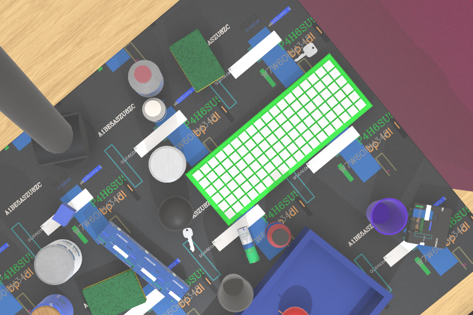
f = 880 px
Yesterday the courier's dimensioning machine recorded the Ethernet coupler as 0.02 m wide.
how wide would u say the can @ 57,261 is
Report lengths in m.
0.07
